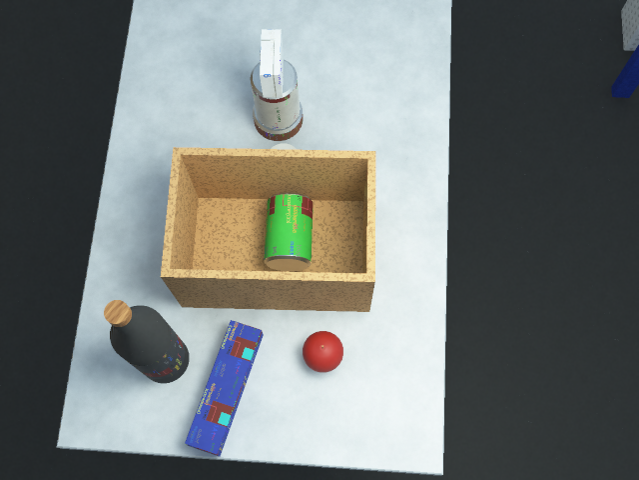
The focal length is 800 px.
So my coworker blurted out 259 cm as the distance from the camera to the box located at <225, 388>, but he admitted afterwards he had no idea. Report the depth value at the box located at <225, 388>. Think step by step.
Real size ≈ 19.5 cm
Edge pixels: (202, 450), (246, 325)
Apparent size = √((246 - 202)² + (450 - 325)²) = 133 px
Depth = focal length × real size / apparent size = 800 × 19.5 / 133 = 117.3 cm
